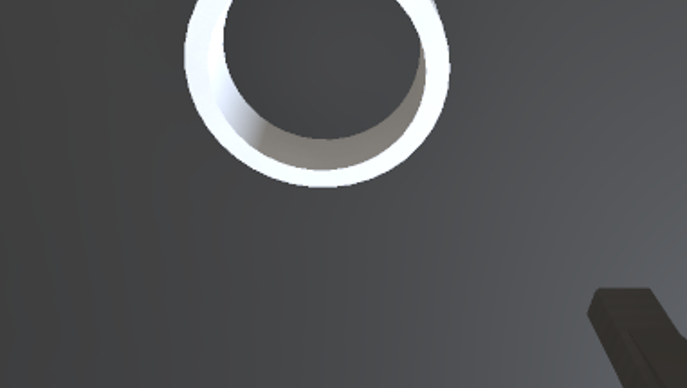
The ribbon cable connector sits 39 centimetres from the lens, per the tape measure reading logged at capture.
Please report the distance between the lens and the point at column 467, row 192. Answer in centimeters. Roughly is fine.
Around 24 centimetres.
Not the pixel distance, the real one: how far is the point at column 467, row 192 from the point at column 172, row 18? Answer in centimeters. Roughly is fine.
Roughly 14 centimetres.
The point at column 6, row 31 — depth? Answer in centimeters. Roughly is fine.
21 centimetres or so.
